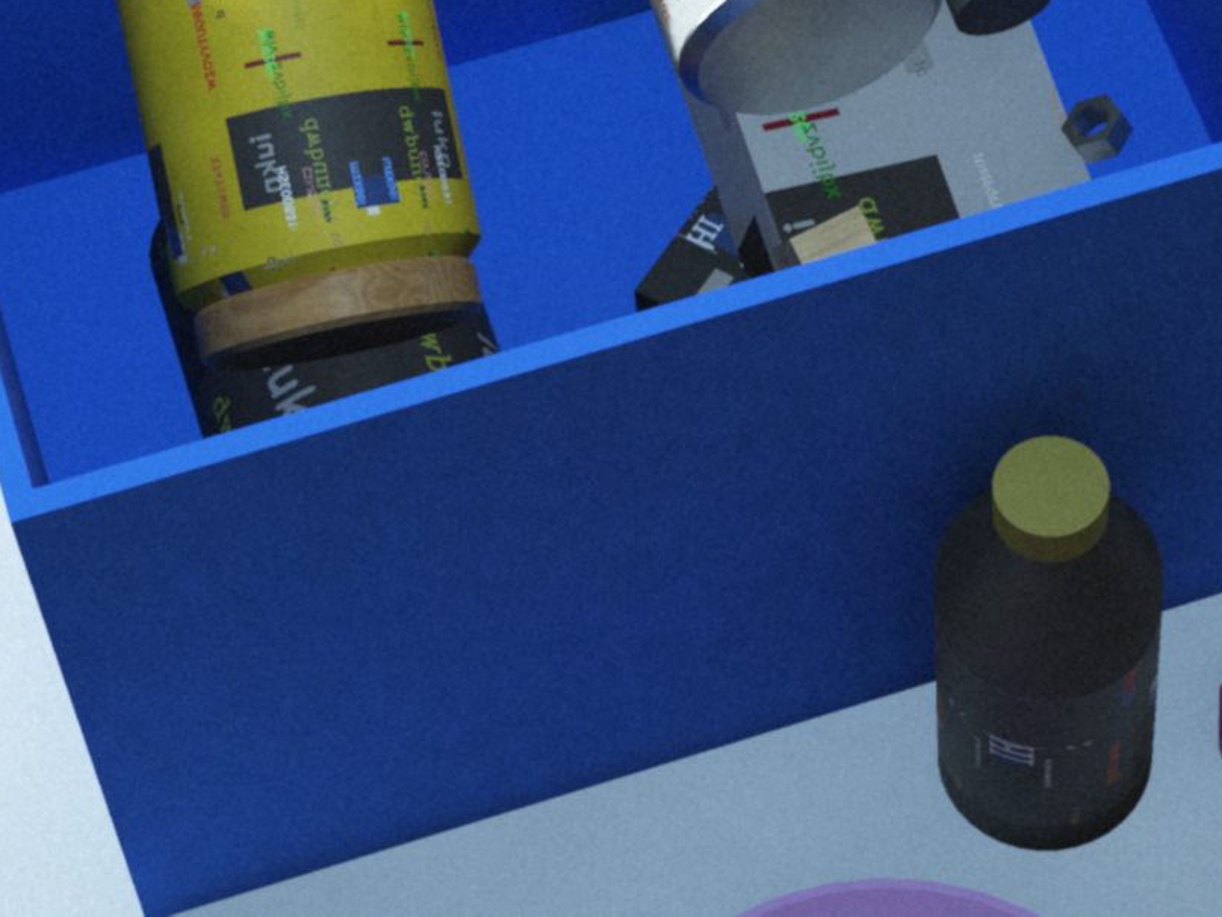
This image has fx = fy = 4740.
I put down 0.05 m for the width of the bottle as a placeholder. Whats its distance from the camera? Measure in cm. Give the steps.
Actual span ~ 5.9 cm
Endpoints: (935, 643), (1159, 643)
Span in the image = 1159 - 935 = 224 px
Distance from the camera = focal length * actual span / span in the image = 4740 * 5.9 / 224 = 124.8 cm
